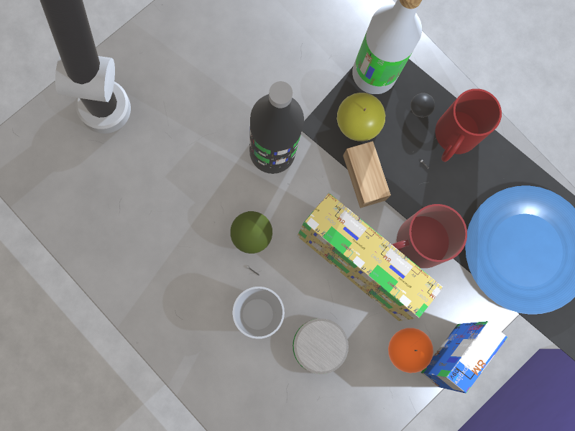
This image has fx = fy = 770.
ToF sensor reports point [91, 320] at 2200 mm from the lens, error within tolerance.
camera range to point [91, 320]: 2200 mm.
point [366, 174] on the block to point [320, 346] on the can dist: 295 mm.
